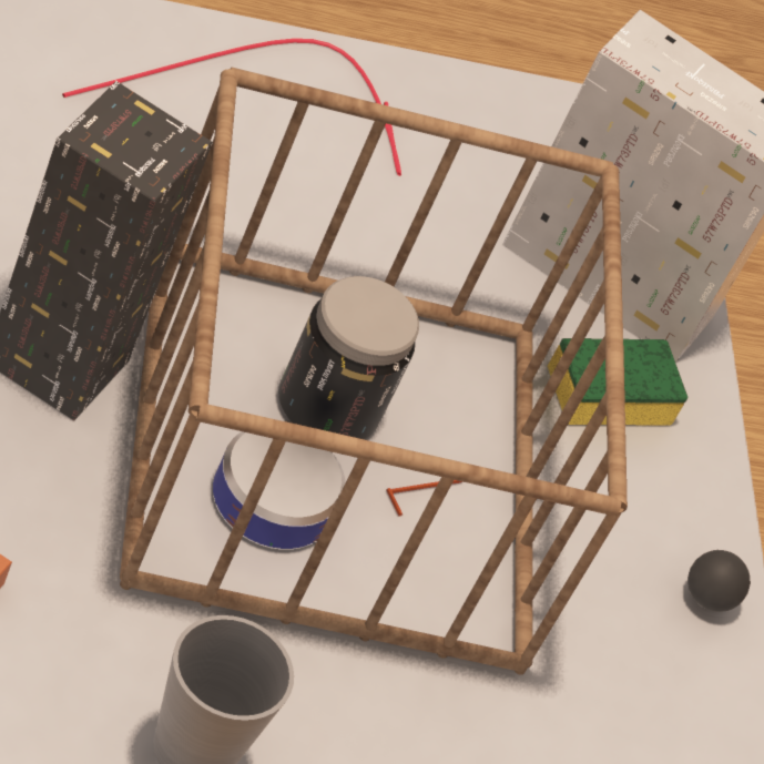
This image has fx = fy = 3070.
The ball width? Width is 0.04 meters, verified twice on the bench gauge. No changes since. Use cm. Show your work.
Actual size = 4.0 cm (as stated)
So the width is 4.0 cm.
